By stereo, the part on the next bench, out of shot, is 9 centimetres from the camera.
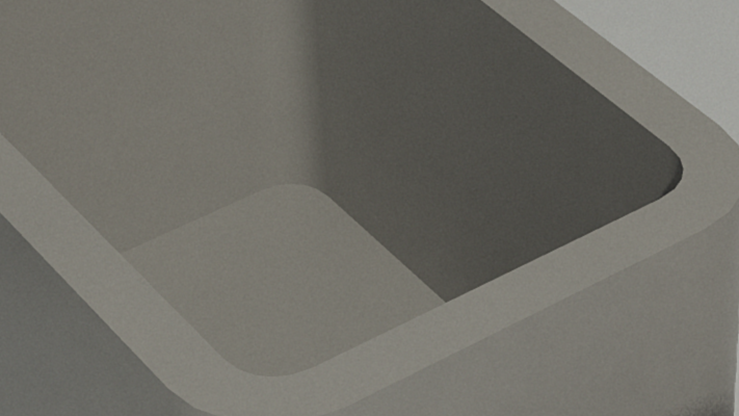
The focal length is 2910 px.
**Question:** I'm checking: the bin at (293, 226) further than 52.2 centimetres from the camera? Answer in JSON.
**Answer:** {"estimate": false}

